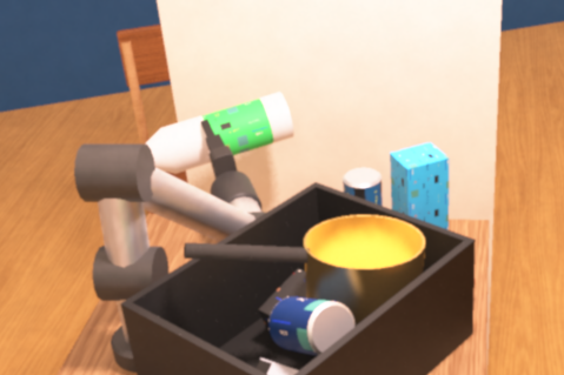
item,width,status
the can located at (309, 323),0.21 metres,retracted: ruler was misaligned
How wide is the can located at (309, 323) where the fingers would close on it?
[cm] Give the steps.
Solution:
Depth ≈ 125.0 cm
Edges: (308, 353), (315, 299)
Size in the image = √((315 - 308)² + (353 - 299)²) = 54 px
Focal length ≈ 960 px
Physical size = depth · size in the image / focal length = 125.0 · 54 / 960 = 7.0 cm
